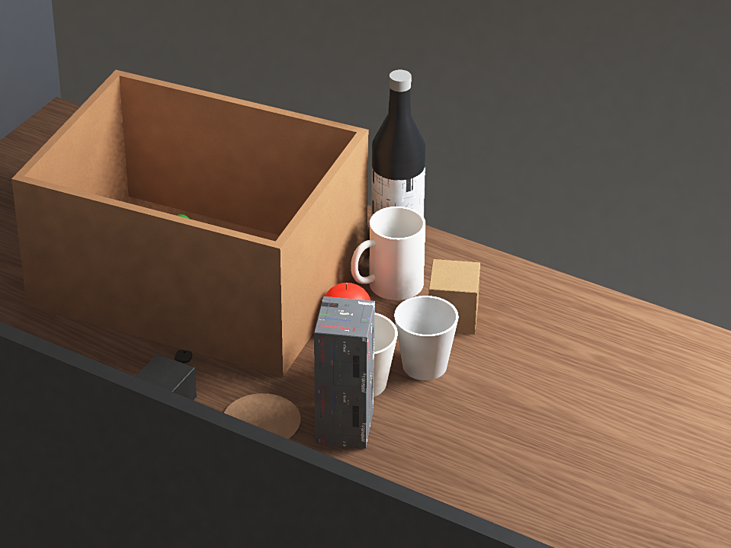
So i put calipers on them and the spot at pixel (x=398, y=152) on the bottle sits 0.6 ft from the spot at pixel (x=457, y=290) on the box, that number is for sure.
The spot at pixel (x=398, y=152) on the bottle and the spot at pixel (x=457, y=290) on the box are 0.6 ft apart.
